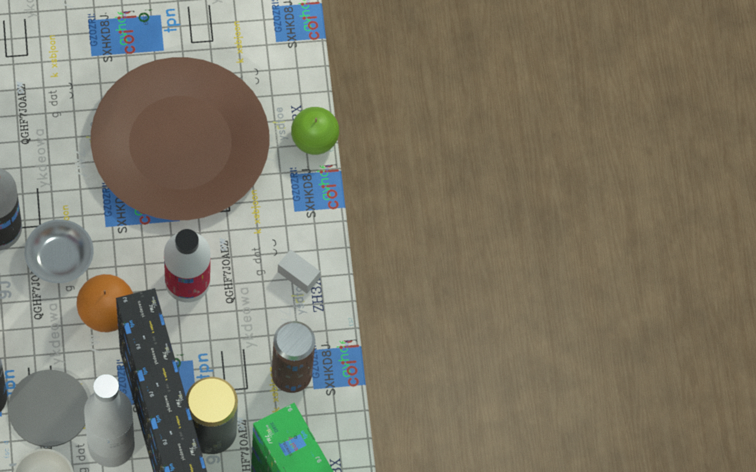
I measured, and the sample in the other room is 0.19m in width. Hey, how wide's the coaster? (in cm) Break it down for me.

Depth ~ 392.2 cm
Endpoints: (8, 404), (84, 411)
Size in the image = sqrt((84 - 8)**2 + (411 - 404)**2) = 76 px
Focal length ~ 3040 px
Actual size = depth * size in the image / focal length = 392.2 * 76 / 3040 = 9.8 cm
